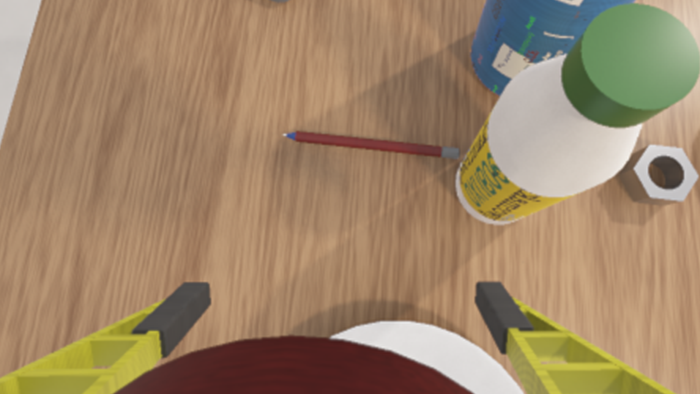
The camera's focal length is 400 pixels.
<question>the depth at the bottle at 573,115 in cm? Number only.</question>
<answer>11</answer>
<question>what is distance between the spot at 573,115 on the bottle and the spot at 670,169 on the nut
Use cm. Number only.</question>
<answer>17.1</answer>
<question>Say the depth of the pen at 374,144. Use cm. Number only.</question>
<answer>24.8</answer>
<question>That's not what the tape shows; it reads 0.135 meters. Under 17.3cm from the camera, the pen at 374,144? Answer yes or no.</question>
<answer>Yes.</answer>
